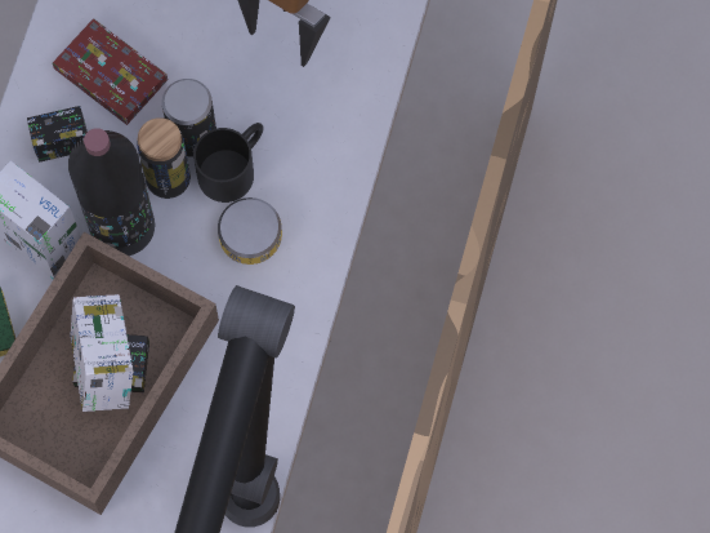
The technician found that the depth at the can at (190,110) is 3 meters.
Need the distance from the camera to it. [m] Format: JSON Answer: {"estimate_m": 3}
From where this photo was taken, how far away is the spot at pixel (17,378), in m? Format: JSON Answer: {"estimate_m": 2.99}
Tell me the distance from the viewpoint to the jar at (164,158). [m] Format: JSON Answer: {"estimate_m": 2.95}
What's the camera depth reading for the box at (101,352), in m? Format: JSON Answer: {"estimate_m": 2.88}
